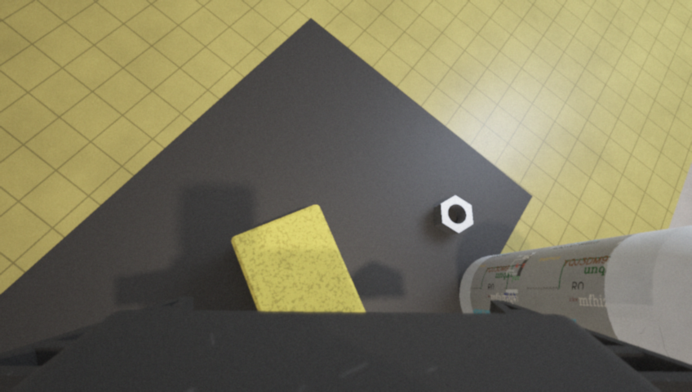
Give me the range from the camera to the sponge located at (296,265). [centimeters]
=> It's 20.3cm away.
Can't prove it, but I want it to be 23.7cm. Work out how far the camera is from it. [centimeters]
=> Somewhere near 20.3cm.
